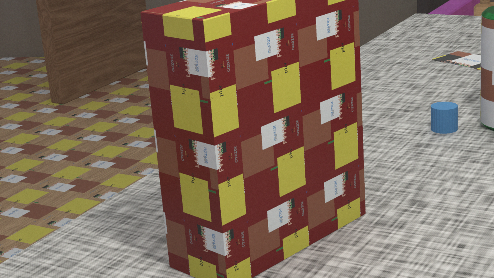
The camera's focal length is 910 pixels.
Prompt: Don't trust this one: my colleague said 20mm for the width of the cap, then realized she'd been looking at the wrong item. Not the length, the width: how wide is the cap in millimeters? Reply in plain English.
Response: Approximately 27mm.

